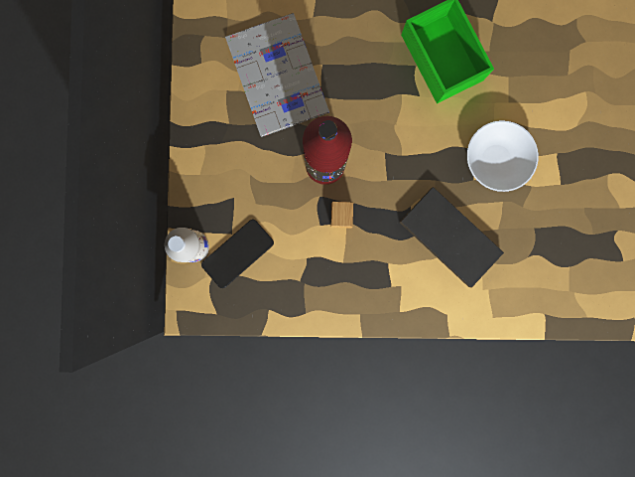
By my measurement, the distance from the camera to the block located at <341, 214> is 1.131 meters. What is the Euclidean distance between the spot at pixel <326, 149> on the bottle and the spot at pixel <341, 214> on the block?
0.247 meters.

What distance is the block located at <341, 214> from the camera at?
1.131 meters.

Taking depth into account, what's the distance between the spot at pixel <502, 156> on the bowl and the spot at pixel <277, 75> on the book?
0.527 meters.

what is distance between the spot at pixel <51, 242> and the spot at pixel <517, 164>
1.471 meters.

